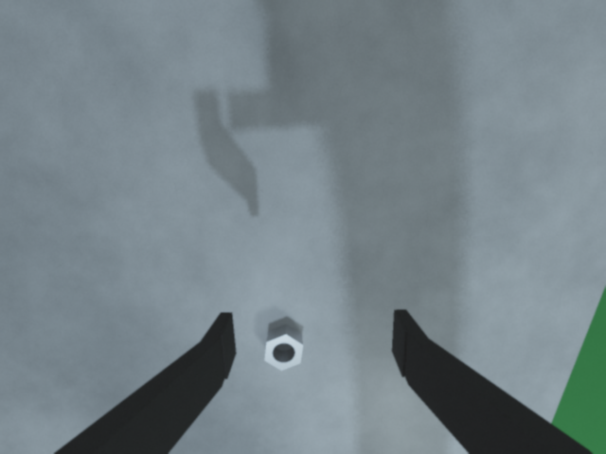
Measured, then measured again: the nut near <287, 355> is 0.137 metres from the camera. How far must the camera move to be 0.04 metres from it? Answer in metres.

Going by the figure you gave, it's 0.097 metres.

